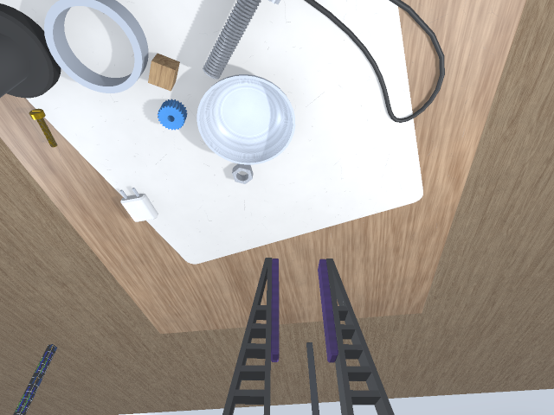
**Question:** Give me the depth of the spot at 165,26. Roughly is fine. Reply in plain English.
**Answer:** 34 cm from the camera.

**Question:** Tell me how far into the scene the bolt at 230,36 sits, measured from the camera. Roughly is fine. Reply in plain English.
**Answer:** About 31 cm.

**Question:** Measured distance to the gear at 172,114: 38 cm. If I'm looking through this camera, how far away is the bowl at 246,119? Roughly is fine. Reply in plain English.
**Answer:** That's 40 cm.

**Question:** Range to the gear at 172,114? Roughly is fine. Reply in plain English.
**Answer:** The depth is 38 cm.

